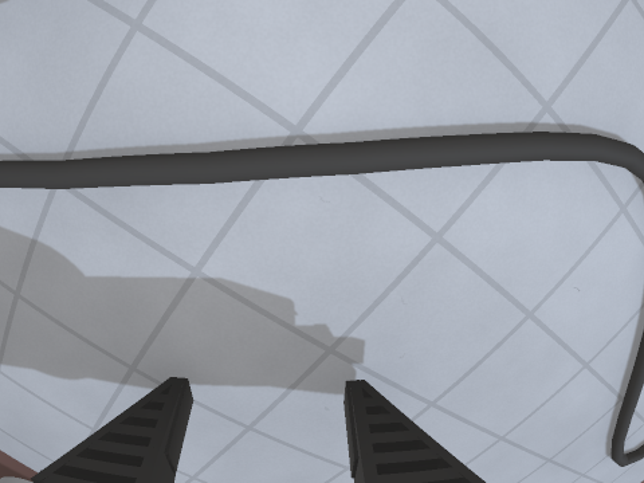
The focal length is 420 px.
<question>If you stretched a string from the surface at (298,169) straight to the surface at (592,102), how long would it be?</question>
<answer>~0.075 m</answer>
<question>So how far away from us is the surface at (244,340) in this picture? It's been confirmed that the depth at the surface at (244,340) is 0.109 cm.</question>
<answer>0.109 cm can't be right. It looks like about 0.109 m.</answer>
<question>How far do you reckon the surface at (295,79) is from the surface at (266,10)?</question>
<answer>~0.016 m</answer>
